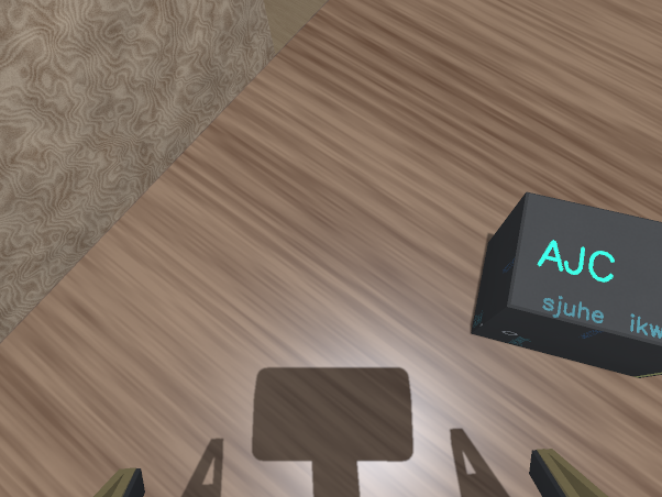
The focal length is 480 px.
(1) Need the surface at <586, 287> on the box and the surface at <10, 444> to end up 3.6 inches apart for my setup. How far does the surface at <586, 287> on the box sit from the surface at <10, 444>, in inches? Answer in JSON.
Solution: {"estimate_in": 8.5}
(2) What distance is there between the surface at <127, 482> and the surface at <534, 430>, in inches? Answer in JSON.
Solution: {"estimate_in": 5.8}
